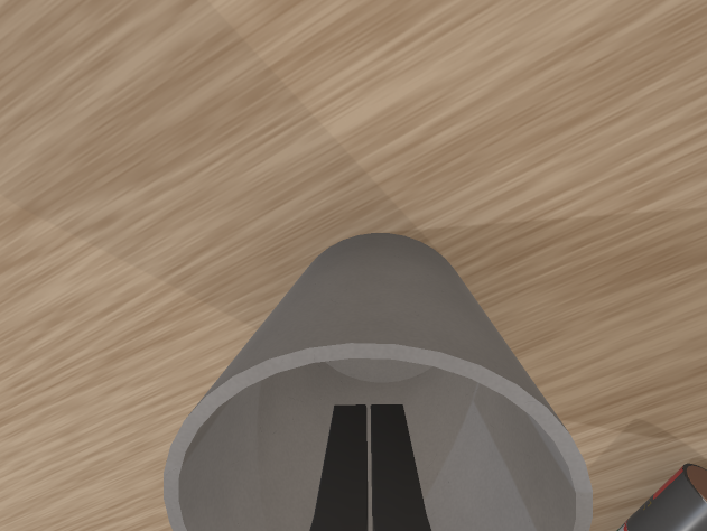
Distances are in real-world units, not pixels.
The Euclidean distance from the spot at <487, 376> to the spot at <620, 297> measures 0.103m.
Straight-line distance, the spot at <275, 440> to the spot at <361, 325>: 0.069m.
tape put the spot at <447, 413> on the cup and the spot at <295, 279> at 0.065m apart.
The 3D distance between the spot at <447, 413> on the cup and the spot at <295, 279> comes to 0.065m.
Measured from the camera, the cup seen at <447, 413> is 0.158m away.
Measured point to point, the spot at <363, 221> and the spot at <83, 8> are 0.098m apart.
